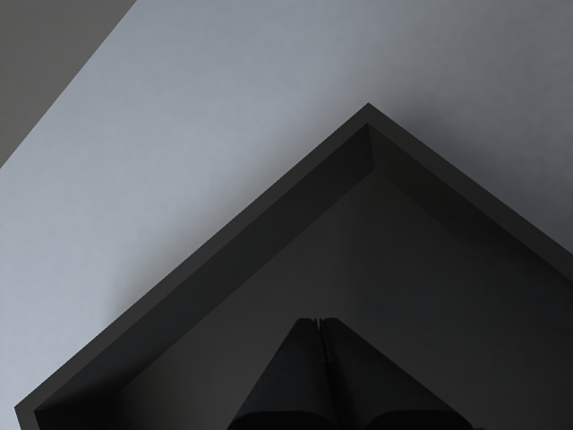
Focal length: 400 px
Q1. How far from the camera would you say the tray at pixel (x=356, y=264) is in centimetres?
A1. 14.9

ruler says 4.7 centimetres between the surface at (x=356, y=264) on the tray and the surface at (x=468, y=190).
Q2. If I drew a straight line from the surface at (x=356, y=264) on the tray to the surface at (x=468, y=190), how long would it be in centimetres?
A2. 4.7

